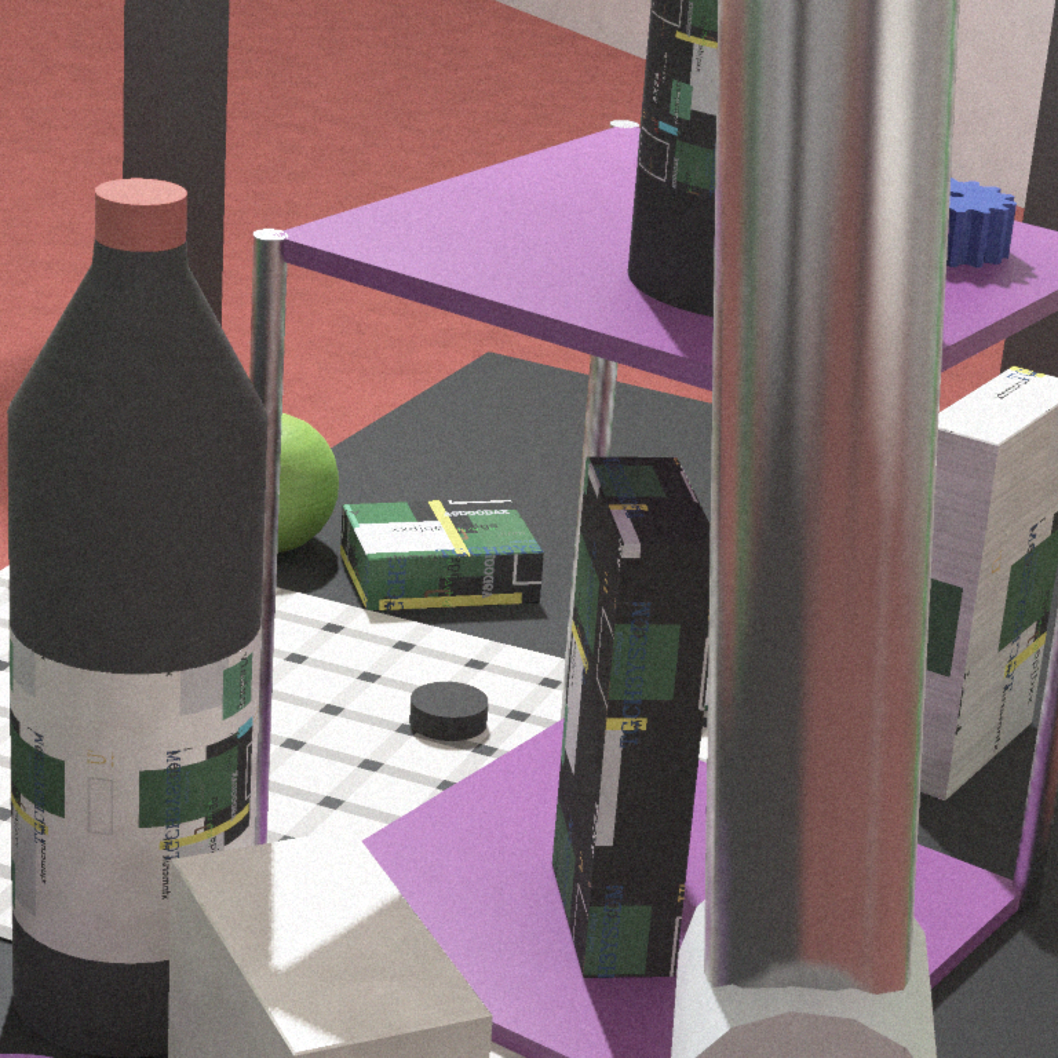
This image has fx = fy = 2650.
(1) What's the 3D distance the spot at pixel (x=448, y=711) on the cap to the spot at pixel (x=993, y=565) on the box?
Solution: ~25.2 centimeters
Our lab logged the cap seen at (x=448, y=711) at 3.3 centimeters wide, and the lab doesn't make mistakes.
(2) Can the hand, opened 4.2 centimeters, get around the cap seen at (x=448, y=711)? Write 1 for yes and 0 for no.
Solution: 1
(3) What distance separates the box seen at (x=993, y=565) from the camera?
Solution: ~109 centimeters
